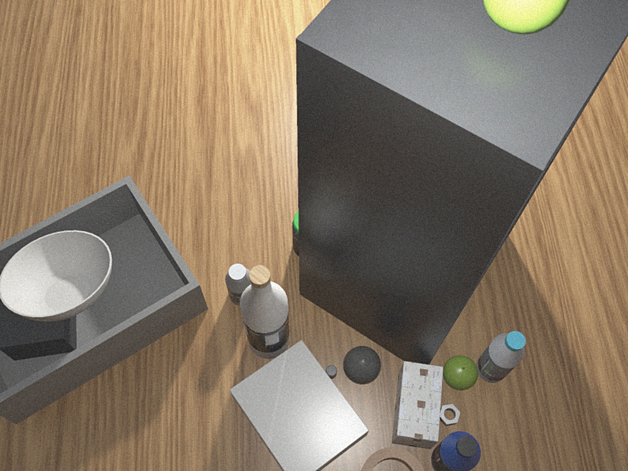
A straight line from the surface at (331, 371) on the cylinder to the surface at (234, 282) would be 232 millimeters long.
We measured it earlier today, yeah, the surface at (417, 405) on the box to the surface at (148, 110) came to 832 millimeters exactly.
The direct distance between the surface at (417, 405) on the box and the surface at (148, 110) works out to 832 millimeters.
